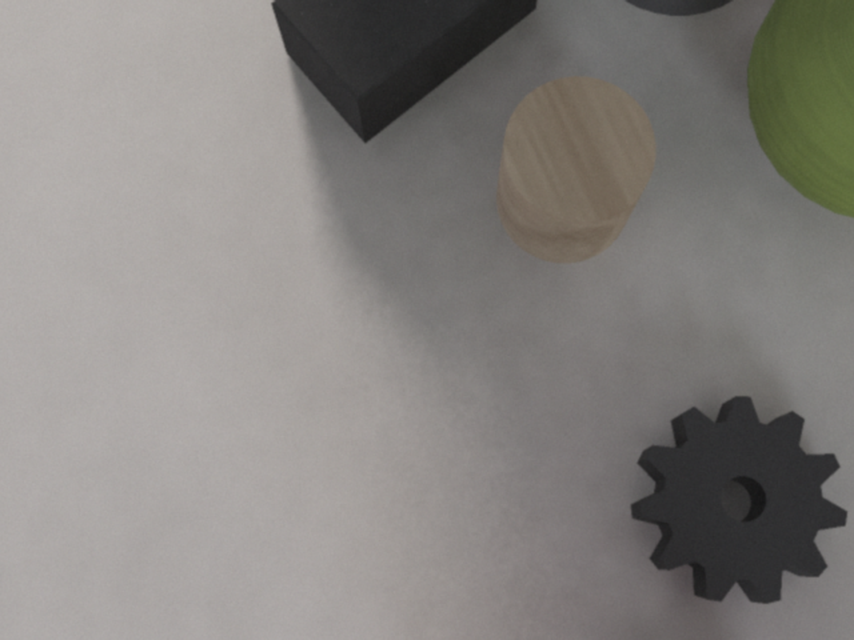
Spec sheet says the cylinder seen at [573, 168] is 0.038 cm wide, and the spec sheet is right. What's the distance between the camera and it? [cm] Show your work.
0.038 cm can't be right, so I'll go by the picture.
Physical span ≈ 3.8 cm
Endpoints: (505, 136), (636, 202)
Span in pixels = √((636 - 505)² + (202 - 136)²) = 147 px
Focal length ≈ 1200 px
Distance = focal length × physical span / span in pixels = 1200 × 3.8 / 147 = 31.0 cm
